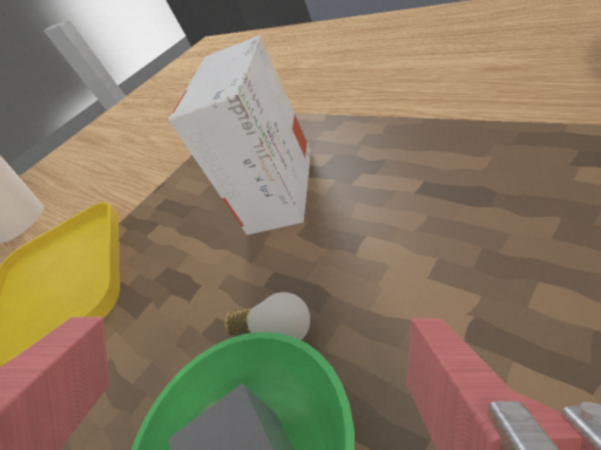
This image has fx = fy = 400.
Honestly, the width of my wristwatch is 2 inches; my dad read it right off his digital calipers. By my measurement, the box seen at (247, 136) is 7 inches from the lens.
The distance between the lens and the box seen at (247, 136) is 7 inches.
